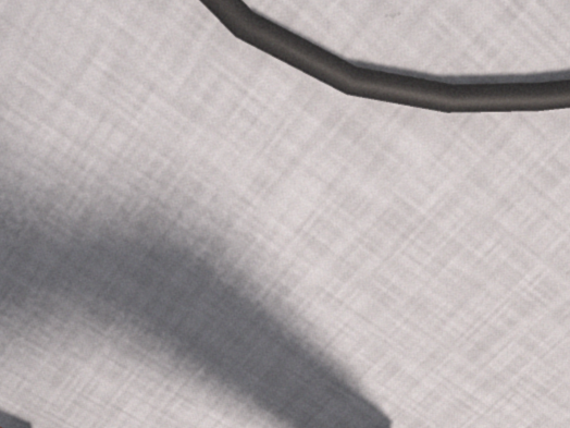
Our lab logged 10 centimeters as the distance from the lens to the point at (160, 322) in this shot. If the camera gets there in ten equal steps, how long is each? 1 centimeter
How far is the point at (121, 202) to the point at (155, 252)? 1.2 centimeters
